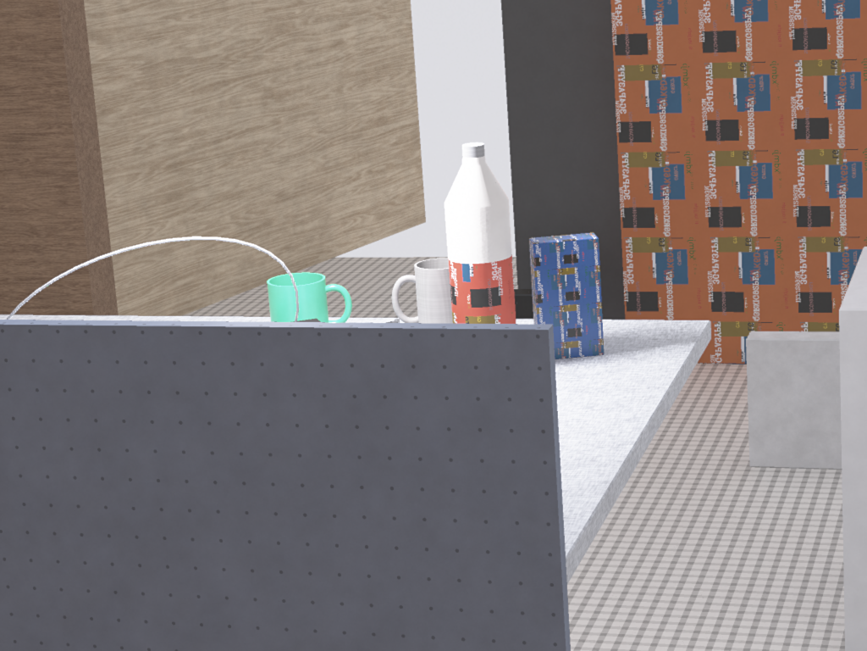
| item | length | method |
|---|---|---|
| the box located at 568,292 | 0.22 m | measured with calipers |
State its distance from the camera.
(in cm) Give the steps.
Actual size ≈ 22.0 cm (given)
Endpoints: (563, 235), (570, 357)
Apparent size = √((570 − 563)² + (357 − 235)²) = 122 px
Focal length ≈ 2040 px
Depth = focal length × actual size / apparent size = 2040 × 22.0 / 122 = 367.9 cm
